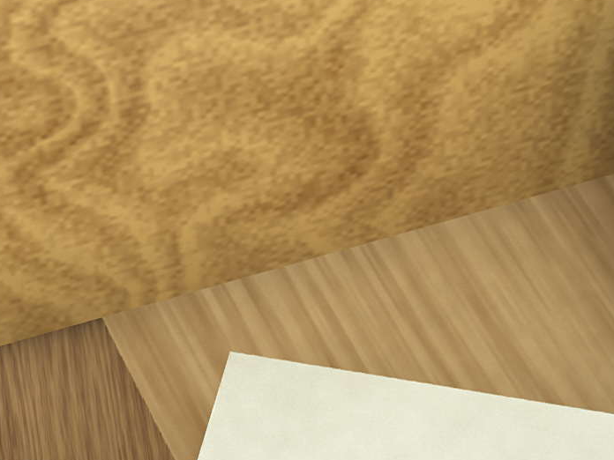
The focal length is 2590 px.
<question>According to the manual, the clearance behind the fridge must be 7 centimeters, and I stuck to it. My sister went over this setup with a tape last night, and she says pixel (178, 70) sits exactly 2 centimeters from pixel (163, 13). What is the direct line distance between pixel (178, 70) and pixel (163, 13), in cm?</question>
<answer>2 cm</answer>
